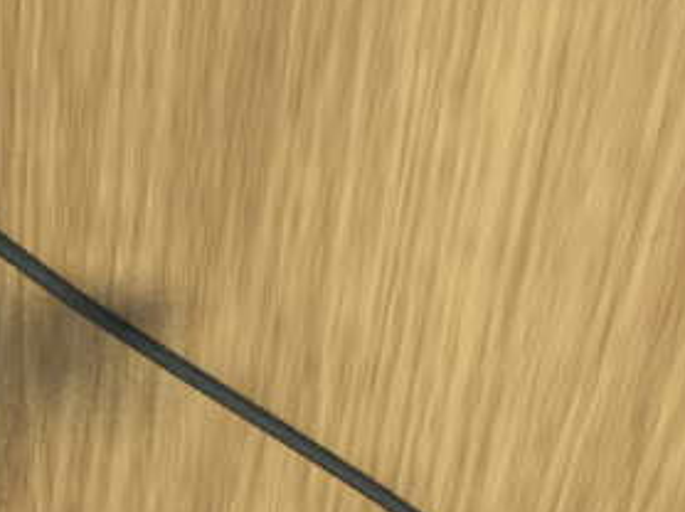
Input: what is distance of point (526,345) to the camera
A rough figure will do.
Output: 24 centimetres
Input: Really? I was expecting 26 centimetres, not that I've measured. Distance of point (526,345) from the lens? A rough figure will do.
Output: 24 centimetres
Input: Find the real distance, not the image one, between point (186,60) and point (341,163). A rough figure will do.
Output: 4 centimetres
